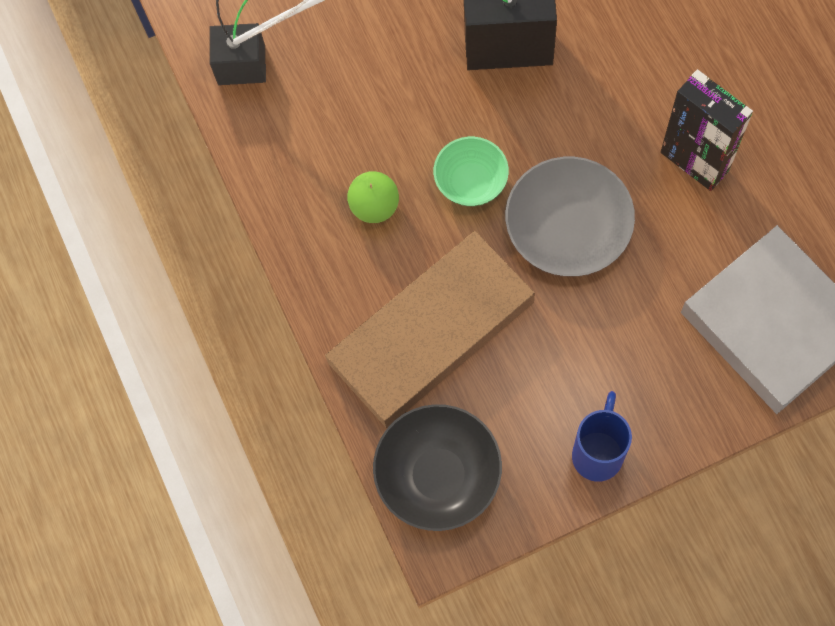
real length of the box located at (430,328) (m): 0.26
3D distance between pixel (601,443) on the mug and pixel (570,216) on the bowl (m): 0.32
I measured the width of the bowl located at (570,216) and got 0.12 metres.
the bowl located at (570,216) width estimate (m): 0.12
